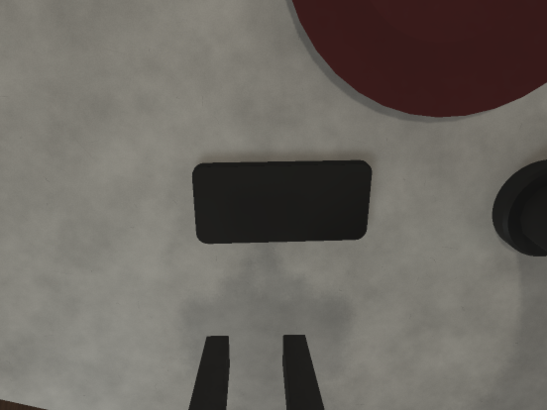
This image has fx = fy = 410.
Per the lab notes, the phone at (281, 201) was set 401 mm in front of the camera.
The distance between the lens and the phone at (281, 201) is 401 mm.
